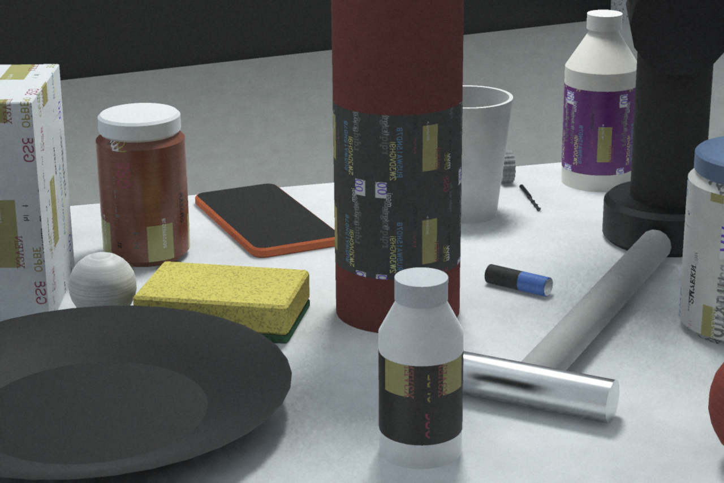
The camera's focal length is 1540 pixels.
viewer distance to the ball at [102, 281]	42 inches
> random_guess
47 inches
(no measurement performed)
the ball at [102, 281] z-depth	42 inches
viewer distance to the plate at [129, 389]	38 inches
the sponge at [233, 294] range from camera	41 inches
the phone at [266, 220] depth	50 inches
